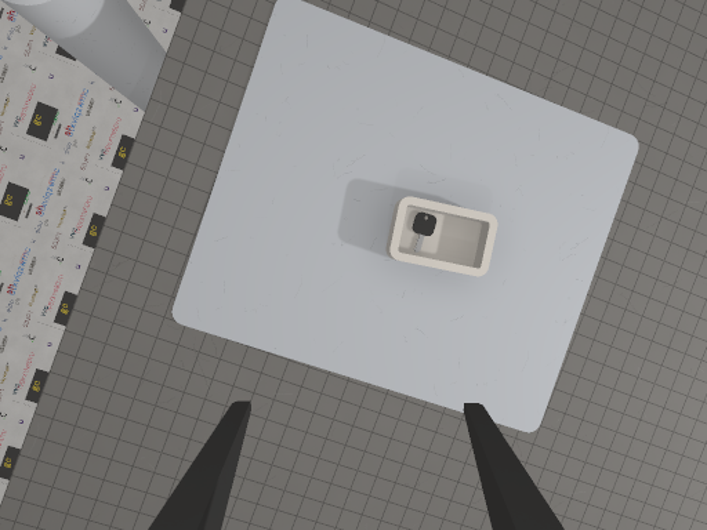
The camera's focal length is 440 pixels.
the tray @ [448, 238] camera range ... 0.445m
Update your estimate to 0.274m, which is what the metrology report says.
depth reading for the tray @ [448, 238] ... 0.274m
